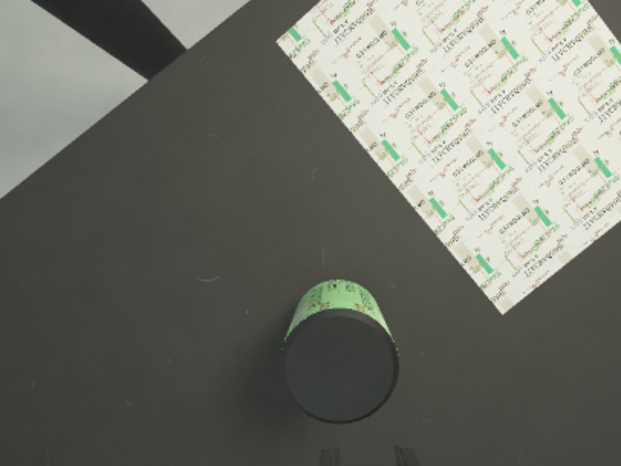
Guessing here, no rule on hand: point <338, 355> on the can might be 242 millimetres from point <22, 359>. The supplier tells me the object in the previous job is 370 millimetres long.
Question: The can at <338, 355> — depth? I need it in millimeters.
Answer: 251 millimetres.

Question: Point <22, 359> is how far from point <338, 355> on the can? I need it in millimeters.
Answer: 301 millimetres.

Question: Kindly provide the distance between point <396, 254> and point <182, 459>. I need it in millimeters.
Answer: 265 millimetres.

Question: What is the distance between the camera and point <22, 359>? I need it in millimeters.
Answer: 380 millimetres.

